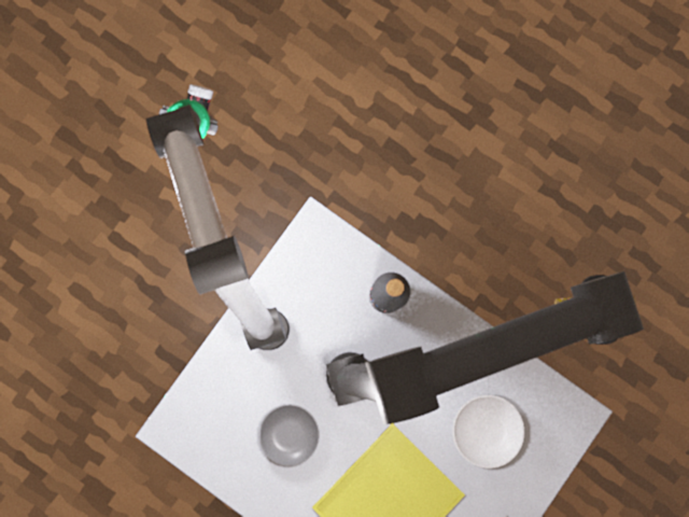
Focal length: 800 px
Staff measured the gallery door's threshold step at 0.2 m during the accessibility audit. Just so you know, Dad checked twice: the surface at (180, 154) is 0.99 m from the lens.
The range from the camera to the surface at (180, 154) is 0.99 m.
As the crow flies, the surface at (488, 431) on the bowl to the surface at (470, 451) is 0.04 m.
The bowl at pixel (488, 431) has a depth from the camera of 1.32 m.
